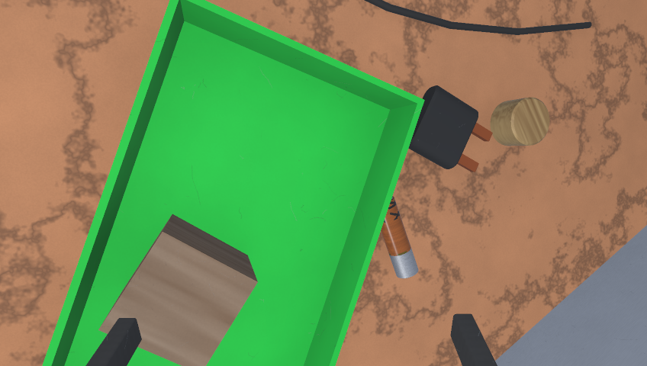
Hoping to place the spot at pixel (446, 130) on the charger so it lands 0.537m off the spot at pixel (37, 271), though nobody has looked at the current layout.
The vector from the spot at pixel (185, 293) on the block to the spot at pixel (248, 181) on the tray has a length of 0.071m.
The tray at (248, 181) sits 0.214m from the camera.
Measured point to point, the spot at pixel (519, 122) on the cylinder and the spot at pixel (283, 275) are 0.173m apart.
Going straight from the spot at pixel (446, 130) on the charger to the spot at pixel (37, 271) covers 0.233m.
